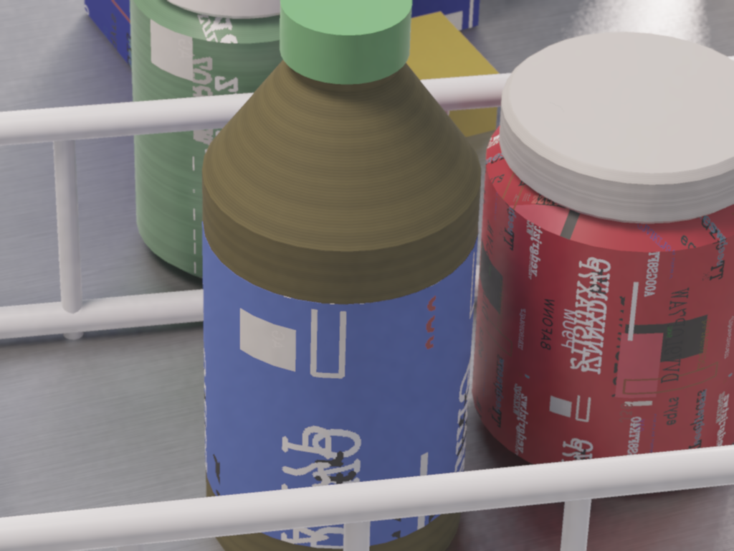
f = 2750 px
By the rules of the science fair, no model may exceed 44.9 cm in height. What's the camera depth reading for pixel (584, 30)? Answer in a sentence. The distance between the lens and pixel (584, 30) is 91.1 cm.
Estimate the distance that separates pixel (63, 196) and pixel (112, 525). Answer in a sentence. A straight line from pixel (63, 196) to pixel (112, 525) would be 16.3 cm long.
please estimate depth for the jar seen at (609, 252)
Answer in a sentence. The jar seen at (609, 252) has a depth from the camera of 67.5 cm.
